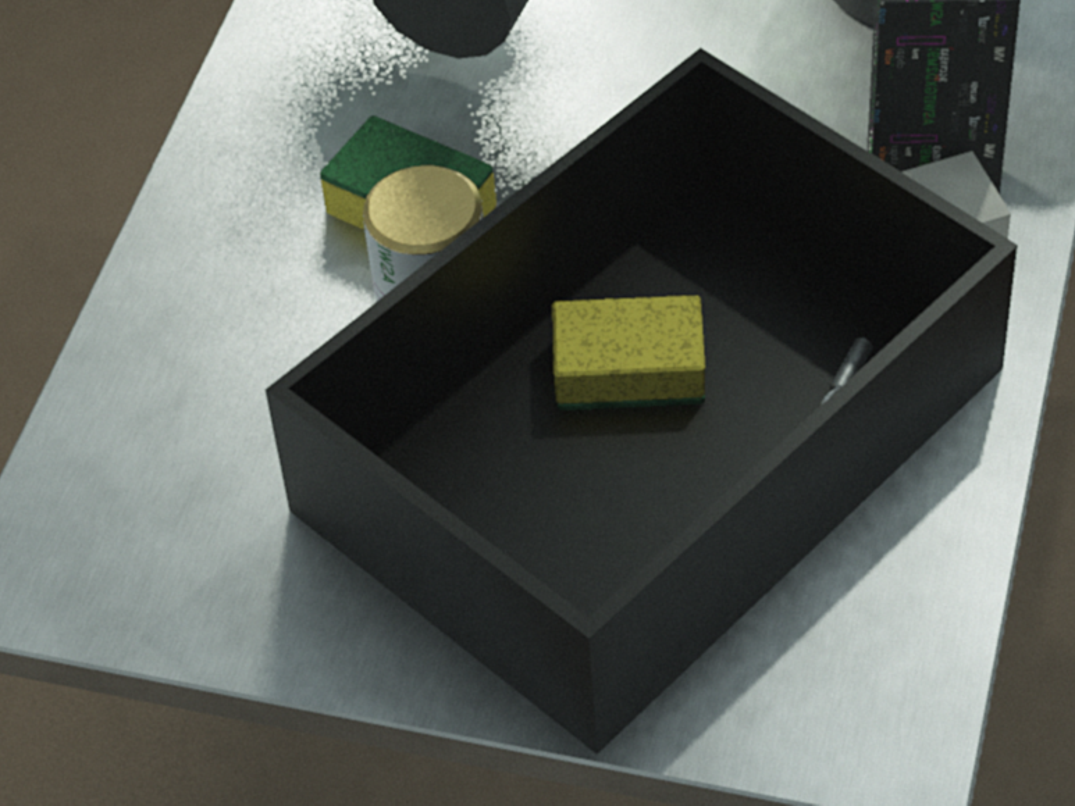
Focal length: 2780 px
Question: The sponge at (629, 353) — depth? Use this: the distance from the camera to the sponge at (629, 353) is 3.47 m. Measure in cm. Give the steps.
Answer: Distance from the camera = 347.0 cm, as given
Answer: 347.0 cm
